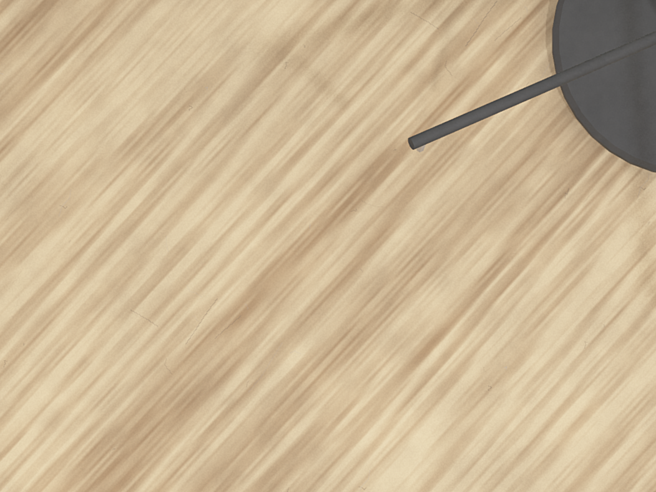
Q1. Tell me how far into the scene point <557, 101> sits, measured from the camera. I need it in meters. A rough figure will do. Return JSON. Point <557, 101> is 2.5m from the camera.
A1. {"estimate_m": 2.5}

